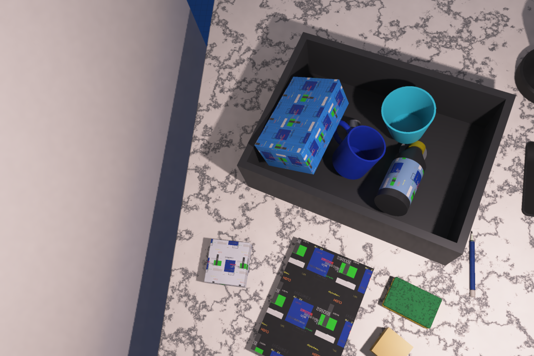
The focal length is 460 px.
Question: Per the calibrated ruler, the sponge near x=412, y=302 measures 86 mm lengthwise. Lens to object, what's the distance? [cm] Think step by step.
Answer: Real size ≈ 8.6 cm (your figure)
Edge pixels: (388, 291), (435, 314)
Size in pixels = √((435 - 388)² + (314 - 291)²) = 52 px
Depth = focal length · real size / size in pixels = 460 · 8.6 / 52 = 76.1 cm
